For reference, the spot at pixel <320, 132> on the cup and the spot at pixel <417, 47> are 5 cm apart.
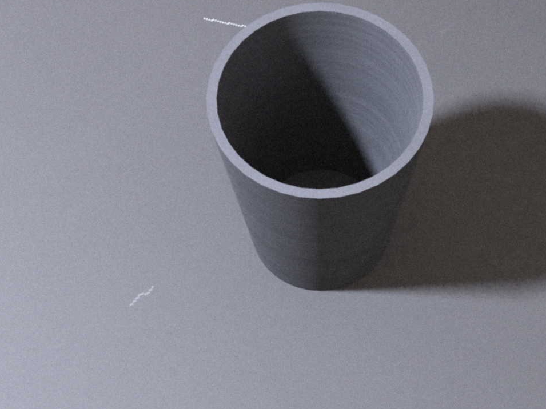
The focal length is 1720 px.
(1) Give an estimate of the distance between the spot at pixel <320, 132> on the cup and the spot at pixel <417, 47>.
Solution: 5 cm.
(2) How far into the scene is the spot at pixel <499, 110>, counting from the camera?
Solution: 46.1 cm.
